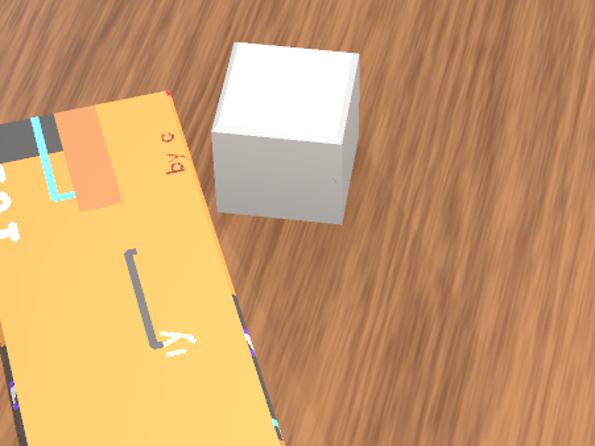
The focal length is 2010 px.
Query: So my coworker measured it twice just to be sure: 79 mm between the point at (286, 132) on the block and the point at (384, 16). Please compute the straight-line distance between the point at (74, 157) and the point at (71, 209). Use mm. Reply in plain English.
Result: I get 12 mm.
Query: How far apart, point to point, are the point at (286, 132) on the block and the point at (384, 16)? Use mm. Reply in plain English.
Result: Straight line: 79 mm.
